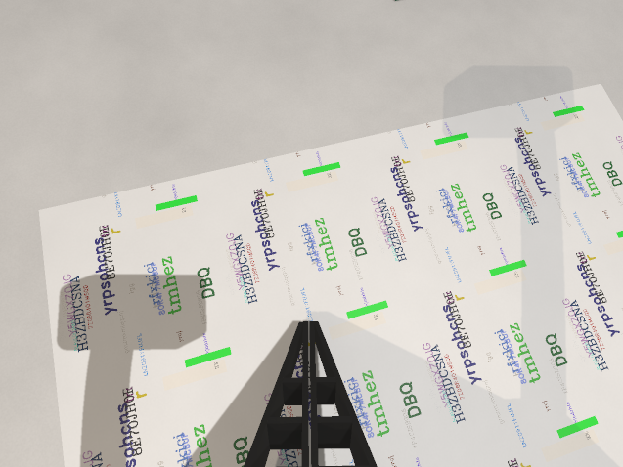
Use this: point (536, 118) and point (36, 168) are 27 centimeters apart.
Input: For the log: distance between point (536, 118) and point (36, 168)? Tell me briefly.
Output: The distance from point (536, 118) to point (36, 168) is 27 centimeters.
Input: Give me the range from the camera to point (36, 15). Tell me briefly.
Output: The depth of point (36, 15) is 21 centimeters.
